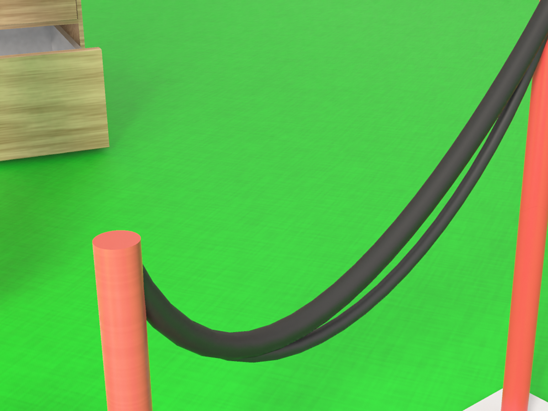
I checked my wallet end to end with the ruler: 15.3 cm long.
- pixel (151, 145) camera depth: 115.2 cm
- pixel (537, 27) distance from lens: 47.5 cm
